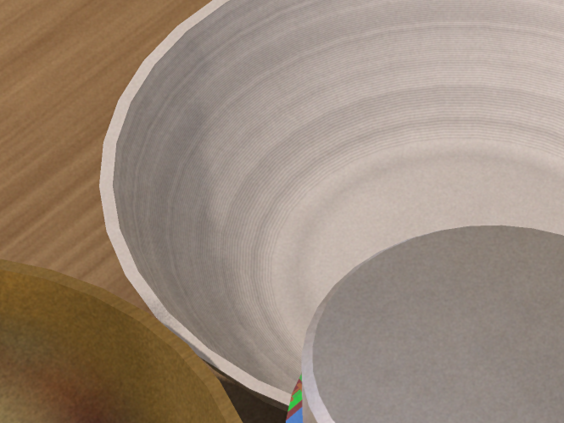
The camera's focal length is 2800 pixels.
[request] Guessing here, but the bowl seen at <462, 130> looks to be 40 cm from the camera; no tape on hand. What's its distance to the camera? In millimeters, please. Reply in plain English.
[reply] Roughly 695 mm from the viewpoint.
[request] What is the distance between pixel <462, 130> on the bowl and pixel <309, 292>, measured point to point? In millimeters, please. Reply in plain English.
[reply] That's roughly 66 mm.
